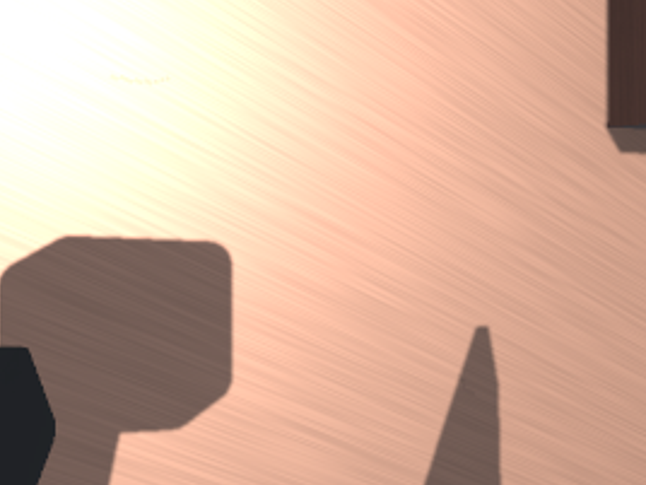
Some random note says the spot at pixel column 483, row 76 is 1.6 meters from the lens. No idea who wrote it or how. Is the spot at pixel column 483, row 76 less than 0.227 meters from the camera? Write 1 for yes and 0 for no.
1
